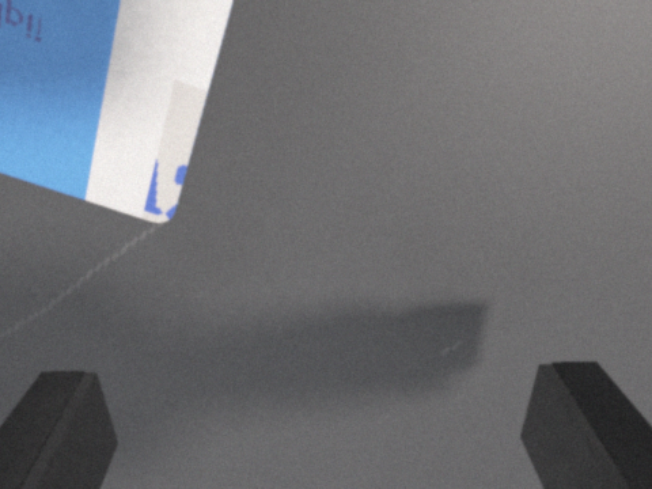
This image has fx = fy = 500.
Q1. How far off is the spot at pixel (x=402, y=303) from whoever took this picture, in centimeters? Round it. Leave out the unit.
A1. 10

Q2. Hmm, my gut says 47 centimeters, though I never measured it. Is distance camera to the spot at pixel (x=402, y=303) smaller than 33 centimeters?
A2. Yes

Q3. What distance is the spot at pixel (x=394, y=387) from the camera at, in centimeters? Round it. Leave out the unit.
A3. 11

